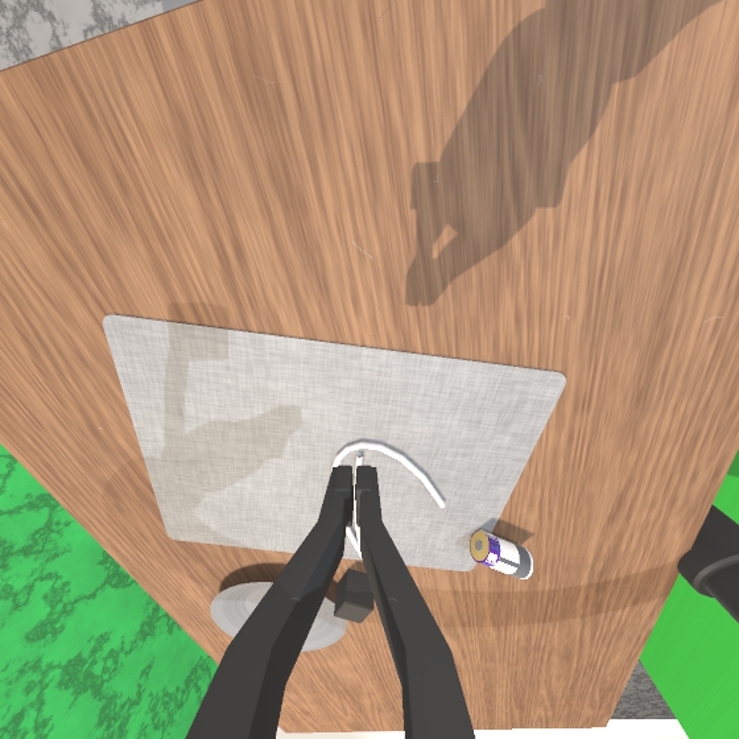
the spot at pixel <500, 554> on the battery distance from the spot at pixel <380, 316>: 28.9 cm
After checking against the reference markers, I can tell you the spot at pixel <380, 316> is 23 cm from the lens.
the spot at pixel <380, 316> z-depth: 23 cm
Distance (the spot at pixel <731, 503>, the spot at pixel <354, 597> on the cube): 62.2 cm
